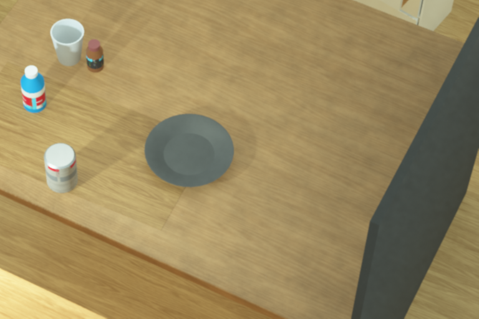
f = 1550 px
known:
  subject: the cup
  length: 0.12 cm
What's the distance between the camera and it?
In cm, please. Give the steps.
0.12 cm can't be right, so I'll go by the picture.
True span ≈ 11.6 cm
Opposite edges: (67, 19), (67, 65)
Span in pixels = 65 − 19 = 46 px
Depth = focal length × true span ÷ span in pixels = 1550 × 11.6 ÷ 46 = 390.9 cm
